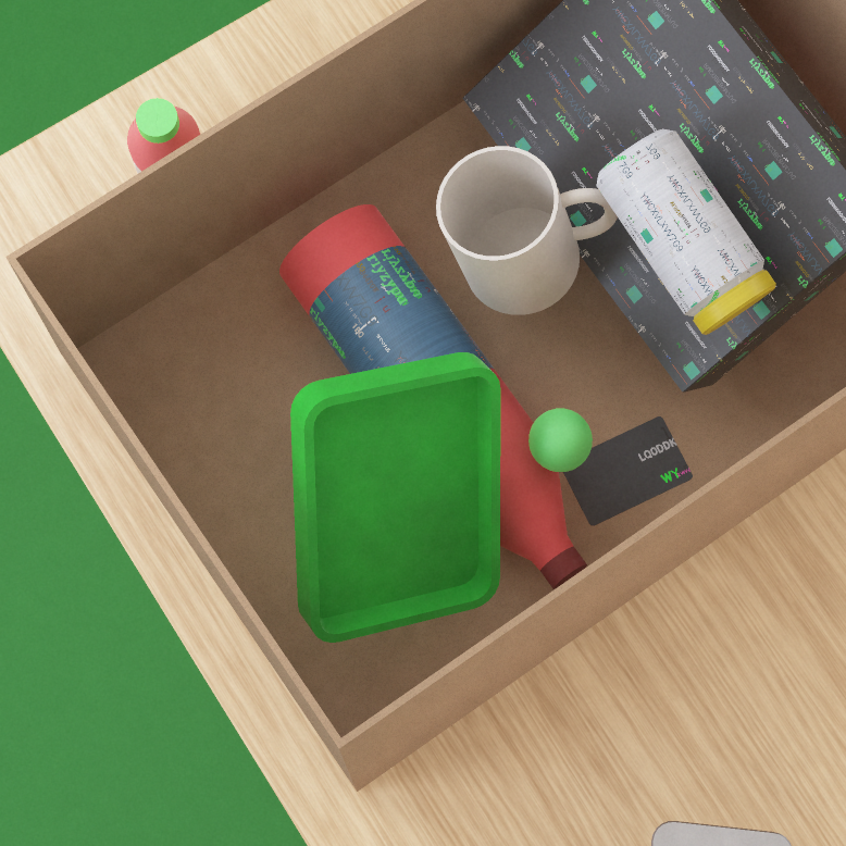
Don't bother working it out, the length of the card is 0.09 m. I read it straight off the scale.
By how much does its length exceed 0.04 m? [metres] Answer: 0.05 m.
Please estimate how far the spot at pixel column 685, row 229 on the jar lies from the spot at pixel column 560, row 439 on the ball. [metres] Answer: ~0.18 m.
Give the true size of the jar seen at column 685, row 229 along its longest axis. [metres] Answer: ~0.14 m.
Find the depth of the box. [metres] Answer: ~1.83 m.
